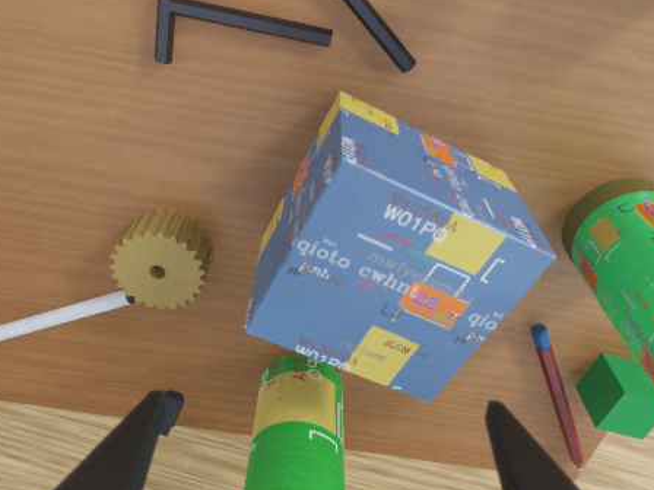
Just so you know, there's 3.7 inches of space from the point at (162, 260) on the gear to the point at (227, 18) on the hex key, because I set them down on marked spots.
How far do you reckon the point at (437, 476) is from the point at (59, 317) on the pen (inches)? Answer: 8.4 inches
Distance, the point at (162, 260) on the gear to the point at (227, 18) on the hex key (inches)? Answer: 3.7 inches
